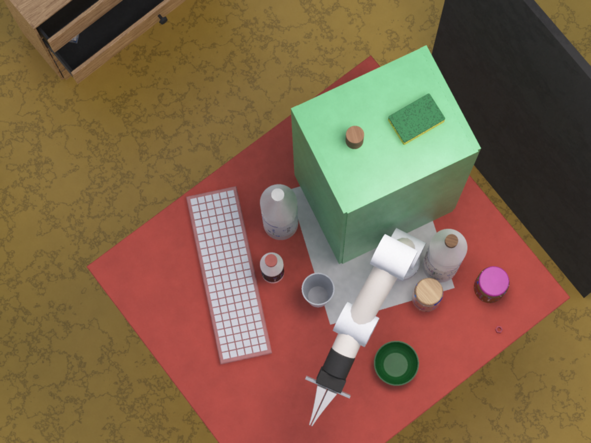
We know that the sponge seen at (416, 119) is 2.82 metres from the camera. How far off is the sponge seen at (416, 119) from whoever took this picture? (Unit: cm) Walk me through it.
Distance = 282.0 cm, as given
Answer: 282.0 cm
